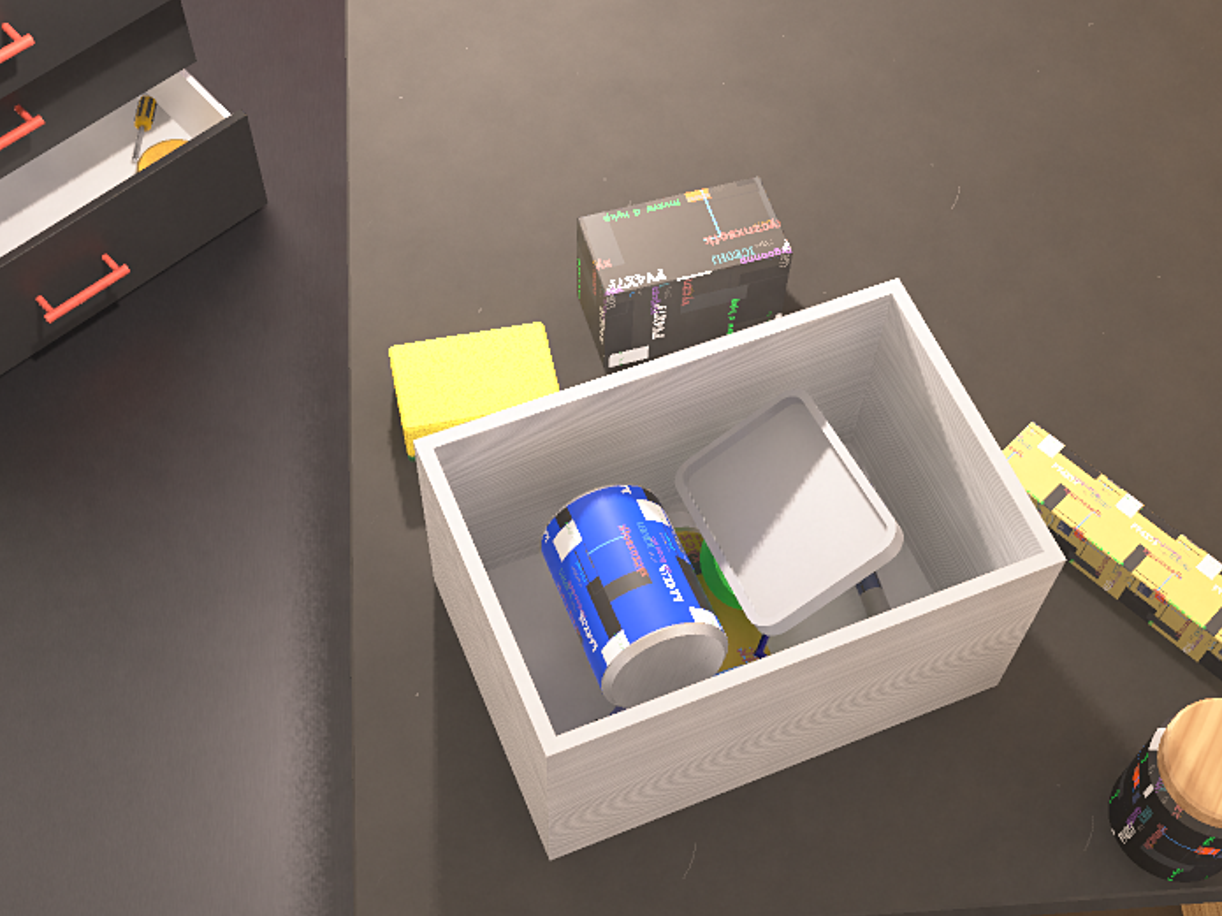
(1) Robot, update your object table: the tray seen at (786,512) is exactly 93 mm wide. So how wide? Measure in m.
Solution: 0.093m.
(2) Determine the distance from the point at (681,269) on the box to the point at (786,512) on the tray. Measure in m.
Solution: Approx. 0.213m.
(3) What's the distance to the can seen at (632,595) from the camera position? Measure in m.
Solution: Approx. 0.908m.
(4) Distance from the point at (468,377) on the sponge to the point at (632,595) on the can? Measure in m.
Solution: Approx. 0.258m.
